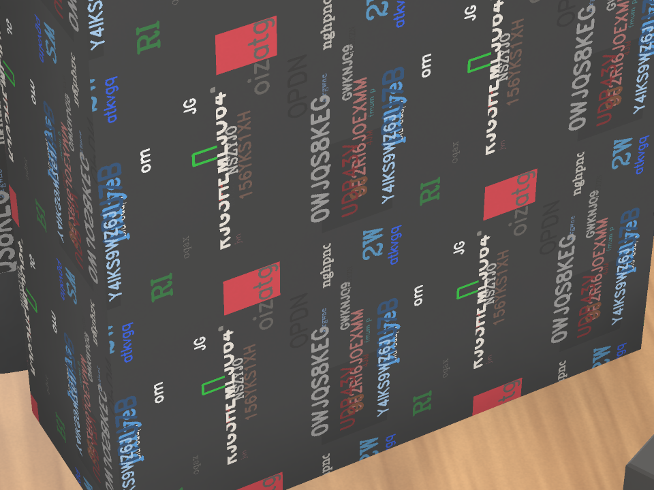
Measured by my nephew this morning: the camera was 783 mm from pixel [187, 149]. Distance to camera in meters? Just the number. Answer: 0.783
